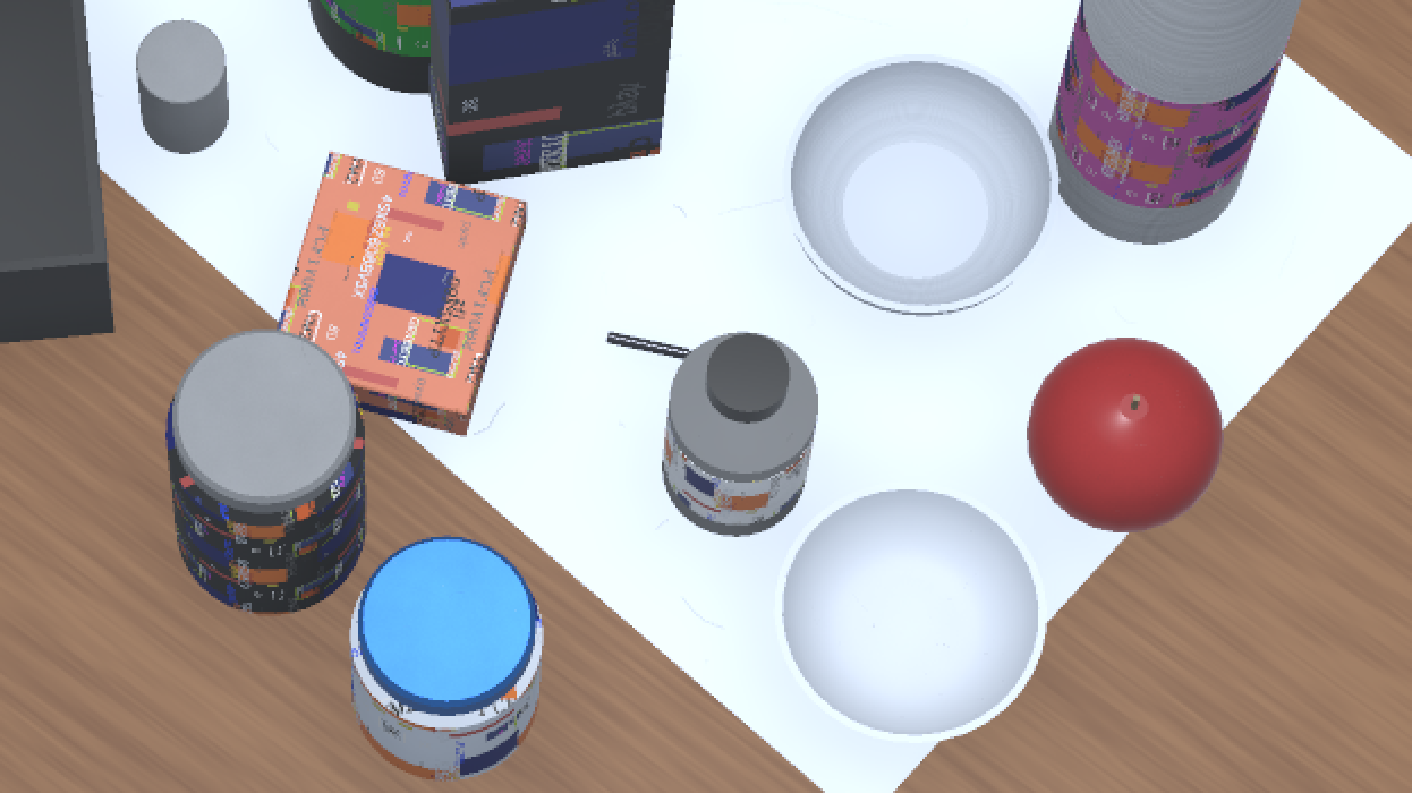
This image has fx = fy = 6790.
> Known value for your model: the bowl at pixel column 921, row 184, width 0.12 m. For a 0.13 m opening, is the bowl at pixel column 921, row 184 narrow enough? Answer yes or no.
Yes.
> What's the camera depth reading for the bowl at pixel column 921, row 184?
3 m from the camera.
